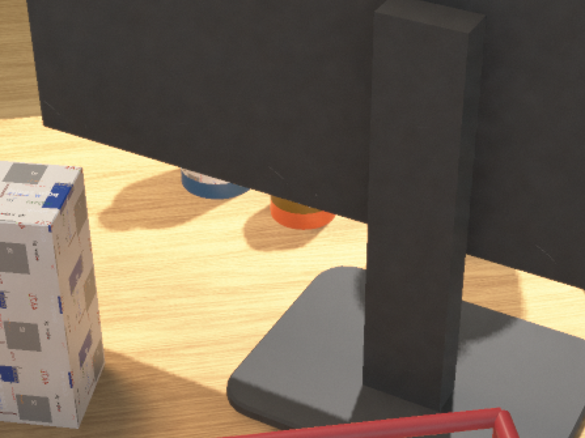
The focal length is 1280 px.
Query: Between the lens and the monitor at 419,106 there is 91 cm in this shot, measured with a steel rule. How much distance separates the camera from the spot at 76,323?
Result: 103.3 cm
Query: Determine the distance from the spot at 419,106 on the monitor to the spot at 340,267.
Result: 34 cm
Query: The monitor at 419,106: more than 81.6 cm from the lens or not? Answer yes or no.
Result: yes
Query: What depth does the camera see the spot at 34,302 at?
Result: 99.2 cm
